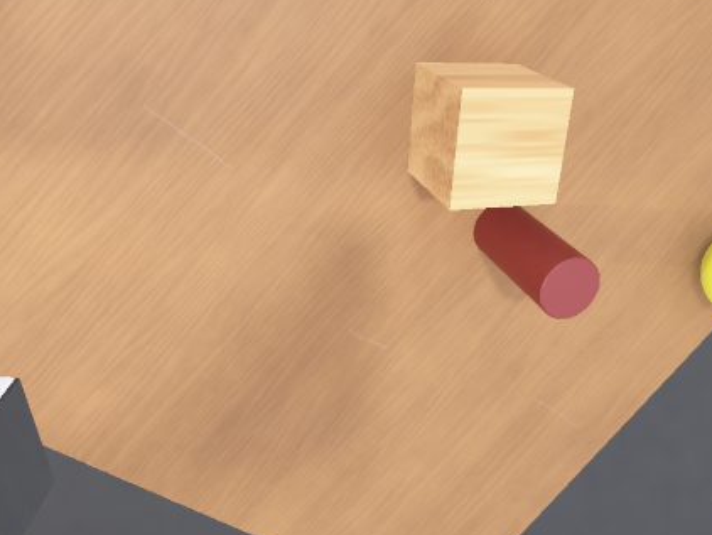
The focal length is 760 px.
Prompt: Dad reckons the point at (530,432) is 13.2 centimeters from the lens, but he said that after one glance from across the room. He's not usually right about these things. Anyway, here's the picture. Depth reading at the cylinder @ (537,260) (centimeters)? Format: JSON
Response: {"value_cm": 35.4}

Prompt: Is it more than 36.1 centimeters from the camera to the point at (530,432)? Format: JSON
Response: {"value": true}

